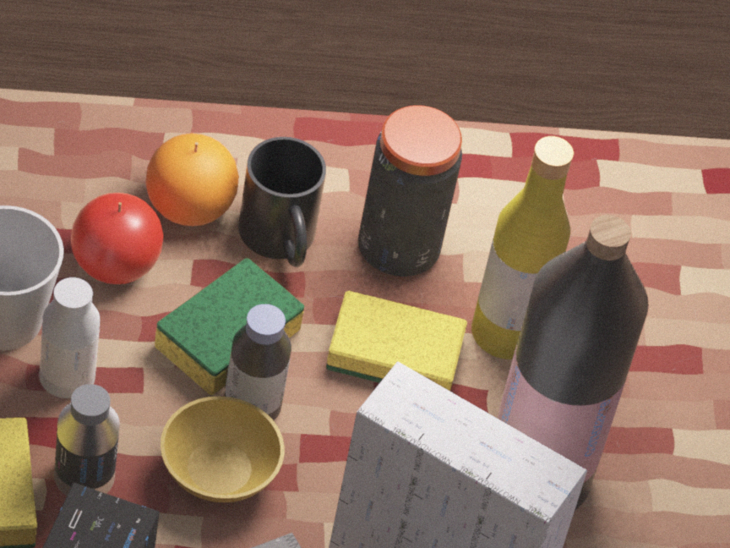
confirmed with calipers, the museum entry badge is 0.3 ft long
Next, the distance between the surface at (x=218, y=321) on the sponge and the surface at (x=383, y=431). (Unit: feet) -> 1
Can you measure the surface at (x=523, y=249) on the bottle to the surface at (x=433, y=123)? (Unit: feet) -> 0.5
